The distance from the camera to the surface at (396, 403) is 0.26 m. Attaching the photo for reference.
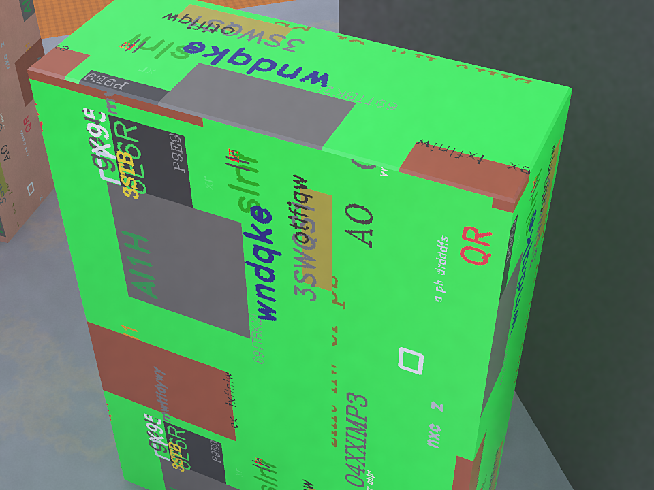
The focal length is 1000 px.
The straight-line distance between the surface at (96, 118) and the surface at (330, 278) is 0.068 m.
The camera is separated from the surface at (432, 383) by 0.249 m.
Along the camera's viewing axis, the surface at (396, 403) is 0.26 m out.
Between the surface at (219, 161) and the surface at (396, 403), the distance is 0.079 m.
